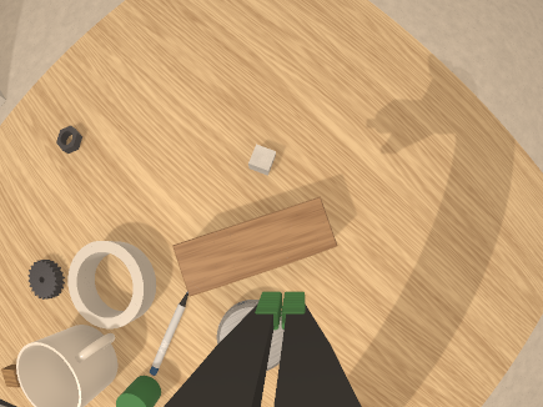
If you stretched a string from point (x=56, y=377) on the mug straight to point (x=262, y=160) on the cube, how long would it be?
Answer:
395 mm
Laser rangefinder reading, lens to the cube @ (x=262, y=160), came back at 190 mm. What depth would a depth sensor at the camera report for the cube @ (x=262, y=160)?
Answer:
190 mm
